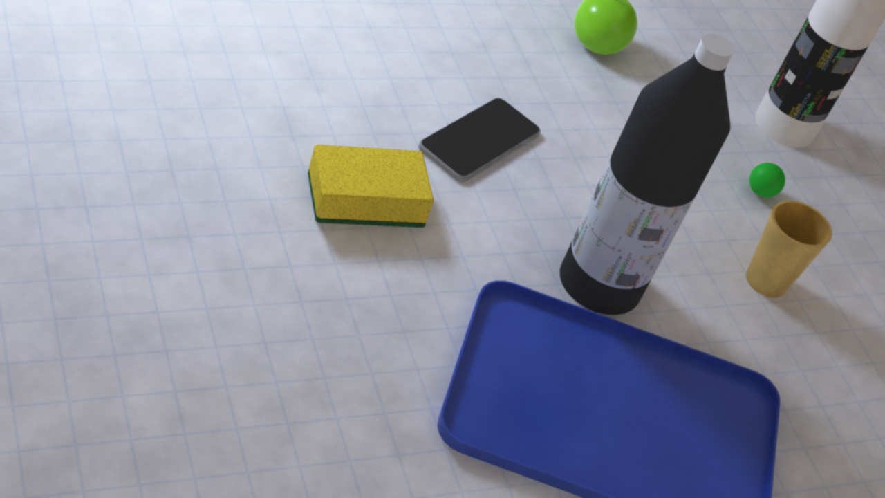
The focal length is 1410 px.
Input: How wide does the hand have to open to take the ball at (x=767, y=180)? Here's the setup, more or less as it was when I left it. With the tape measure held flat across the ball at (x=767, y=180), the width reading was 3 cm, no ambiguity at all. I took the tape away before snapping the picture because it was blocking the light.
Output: 3 cm
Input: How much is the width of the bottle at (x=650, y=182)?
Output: approx. 7 cm
